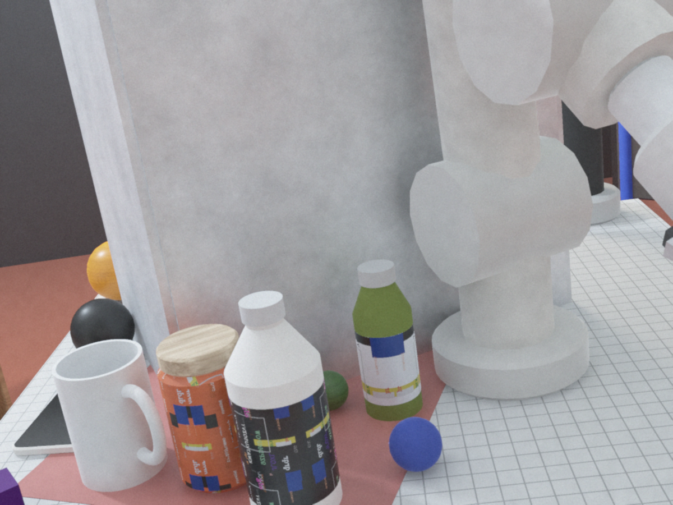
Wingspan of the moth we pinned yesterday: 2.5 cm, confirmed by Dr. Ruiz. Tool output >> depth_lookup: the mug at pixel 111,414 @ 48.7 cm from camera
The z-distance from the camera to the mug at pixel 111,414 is 48.7 cm.
